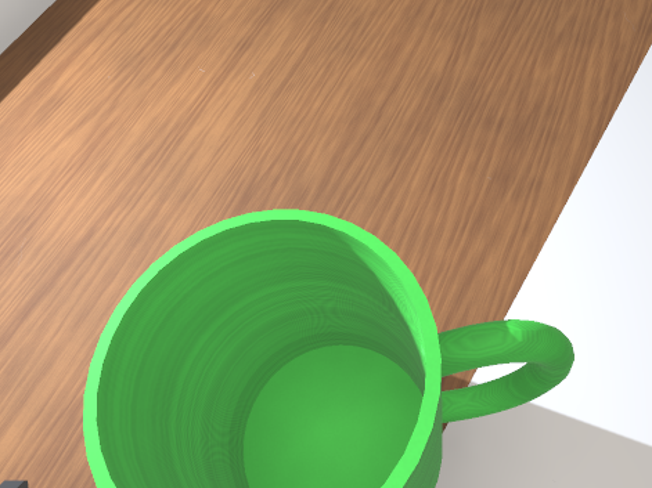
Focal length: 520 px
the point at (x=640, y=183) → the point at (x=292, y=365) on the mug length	17 cm
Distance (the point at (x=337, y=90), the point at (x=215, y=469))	20.3 cm
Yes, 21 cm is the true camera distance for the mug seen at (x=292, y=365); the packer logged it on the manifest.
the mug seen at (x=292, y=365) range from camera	21 cm
